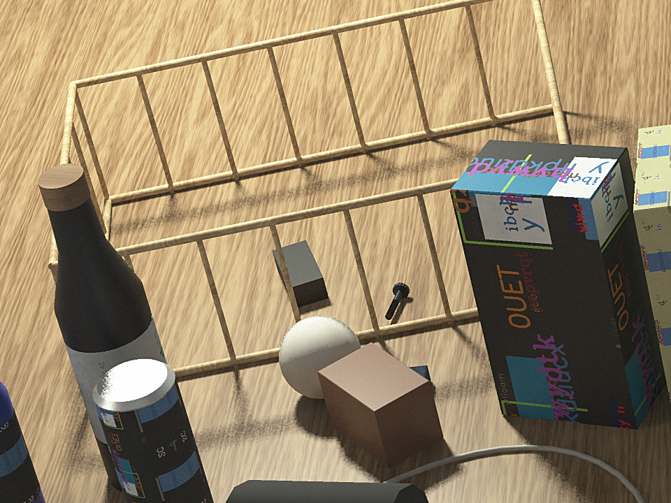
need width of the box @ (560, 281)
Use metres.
0.11m
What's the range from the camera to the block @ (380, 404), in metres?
1.85m
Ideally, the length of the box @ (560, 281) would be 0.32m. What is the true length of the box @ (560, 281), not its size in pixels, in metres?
0.19m
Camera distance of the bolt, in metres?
2.03m
